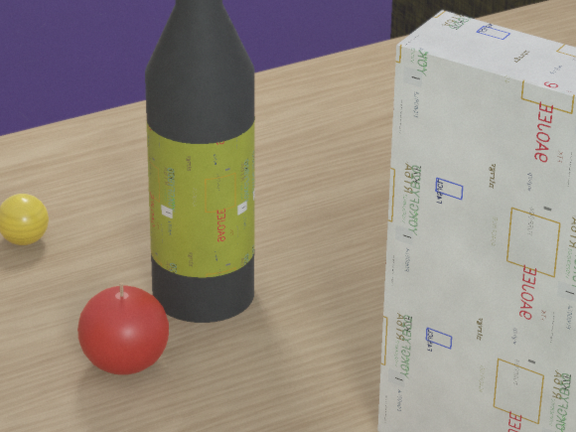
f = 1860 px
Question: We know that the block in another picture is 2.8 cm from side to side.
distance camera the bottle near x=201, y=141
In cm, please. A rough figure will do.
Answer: 127

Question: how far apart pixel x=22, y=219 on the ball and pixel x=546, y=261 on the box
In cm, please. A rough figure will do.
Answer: 47

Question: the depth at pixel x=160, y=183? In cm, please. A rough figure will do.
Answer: 130

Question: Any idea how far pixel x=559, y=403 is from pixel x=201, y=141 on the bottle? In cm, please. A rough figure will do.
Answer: 31

